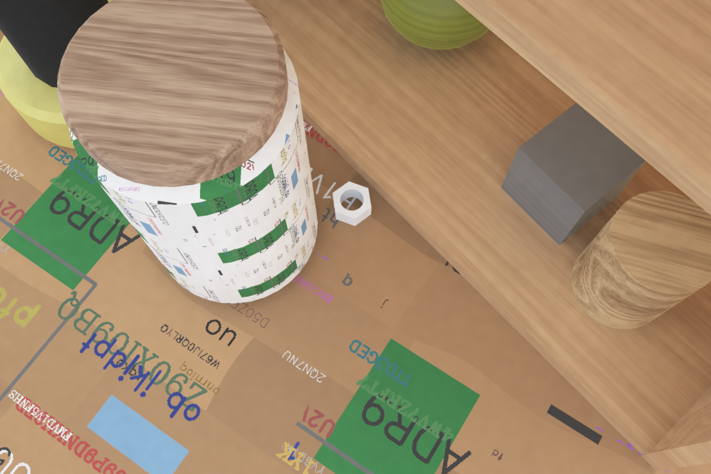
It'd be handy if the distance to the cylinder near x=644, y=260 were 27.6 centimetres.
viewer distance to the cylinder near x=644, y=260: 29 centimetres.
